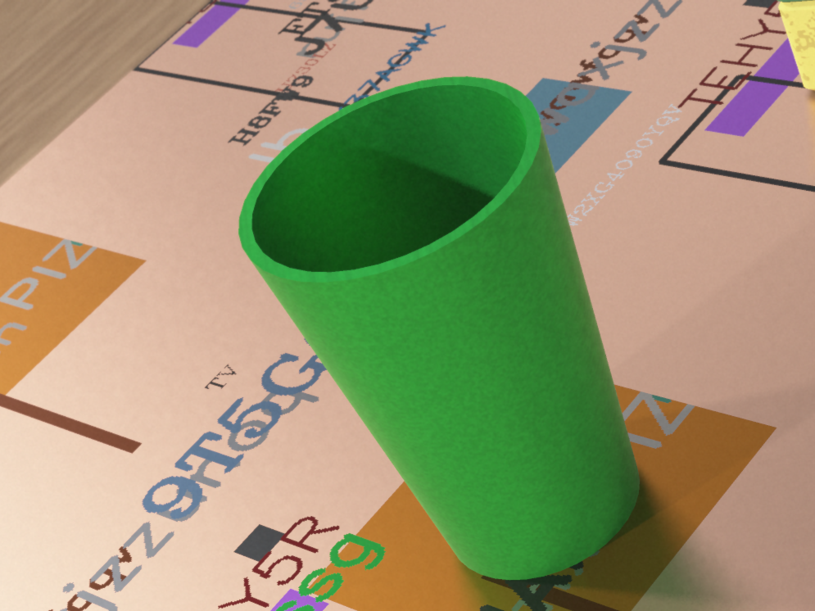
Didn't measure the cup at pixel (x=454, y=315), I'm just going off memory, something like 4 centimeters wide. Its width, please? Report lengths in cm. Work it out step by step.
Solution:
Distance ≈ 47.0 cm
Edge pixels: (354, 409), (577, 253)
Size in the image = √((577 - 354)² + (409 - 253)²) = 272 px
Focal length ≈ 2240 px
Actual size = distance · size in the image / focal length = 47.0 · 272 / 2240 = 5.7 cm
